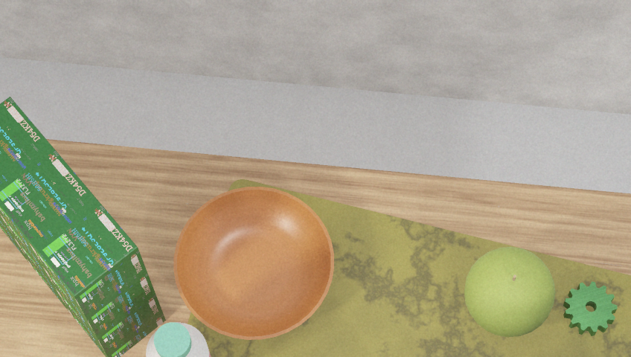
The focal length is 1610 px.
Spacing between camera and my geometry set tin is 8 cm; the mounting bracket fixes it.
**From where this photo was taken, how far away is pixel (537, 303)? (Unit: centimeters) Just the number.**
140

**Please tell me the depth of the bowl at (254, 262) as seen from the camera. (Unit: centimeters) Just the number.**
148

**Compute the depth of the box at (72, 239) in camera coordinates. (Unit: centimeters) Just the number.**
127

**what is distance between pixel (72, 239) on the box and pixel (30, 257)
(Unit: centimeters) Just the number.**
16

